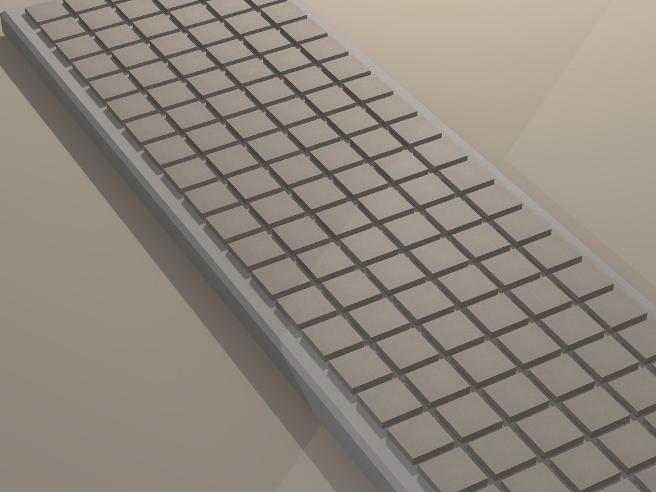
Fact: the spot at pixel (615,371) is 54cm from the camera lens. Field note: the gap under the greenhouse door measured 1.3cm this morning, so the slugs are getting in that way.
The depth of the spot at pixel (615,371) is 54cm.
